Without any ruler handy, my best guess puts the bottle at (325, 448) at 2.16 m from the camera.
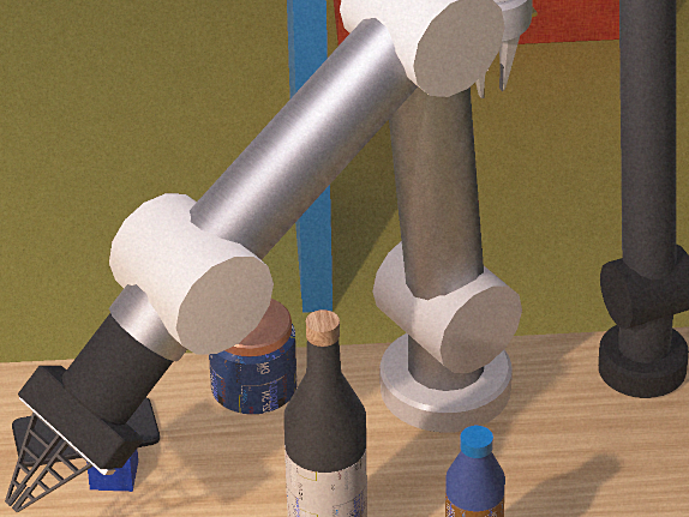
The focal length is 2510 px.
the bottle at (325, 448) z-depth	2.28 m.
